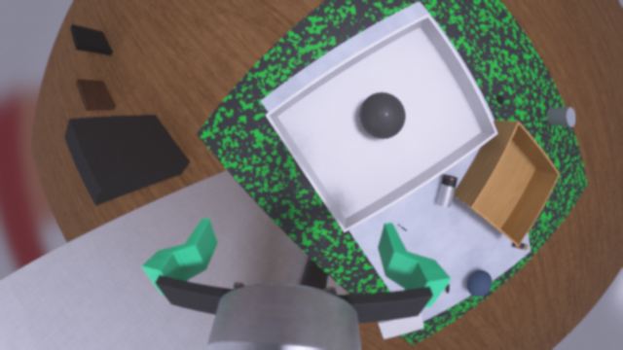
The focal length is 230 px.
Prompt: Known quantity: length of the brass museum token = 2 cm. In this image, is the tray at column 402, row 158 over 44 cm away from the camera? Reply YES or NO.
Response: NO

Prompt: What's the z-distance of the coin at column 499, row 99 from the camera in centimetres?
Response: Around 29 cm

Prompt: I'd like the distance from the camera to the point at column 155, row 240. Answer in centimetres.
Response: Around 41 cm

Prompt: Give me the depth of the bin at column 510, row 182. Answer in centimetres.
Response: Around 31 cm

